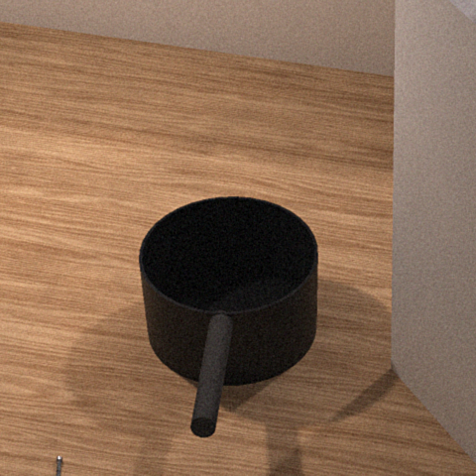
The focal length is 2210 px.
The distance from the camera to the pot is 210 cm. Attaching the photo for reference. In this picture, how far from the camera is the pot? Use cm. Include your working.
Distance from the camera ≈ 210.0 cm (given)
No estimate is needed, so the answer is 210.0 cm.
